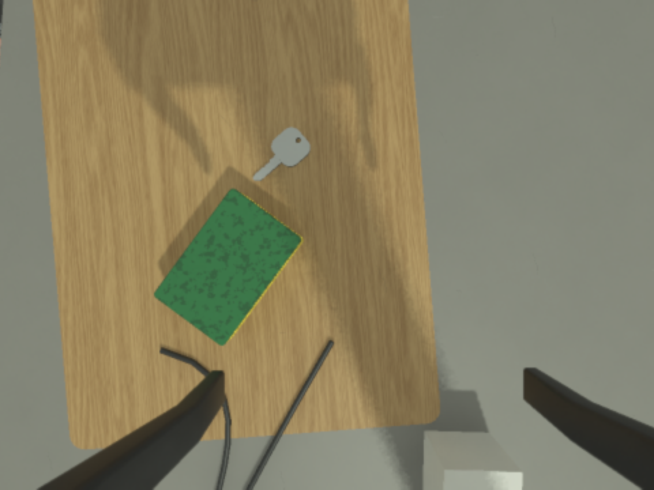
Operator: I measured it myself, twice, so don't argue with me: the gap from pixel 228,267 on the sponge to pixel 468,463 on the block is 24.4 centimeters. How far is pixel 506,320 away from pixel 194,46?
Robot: 37.7 centimeters
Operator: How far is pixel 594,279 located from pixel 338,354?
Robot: 24.2 centimeters
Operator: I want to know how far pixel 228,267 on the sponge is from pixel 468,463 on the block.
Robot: 24.4 centimeters
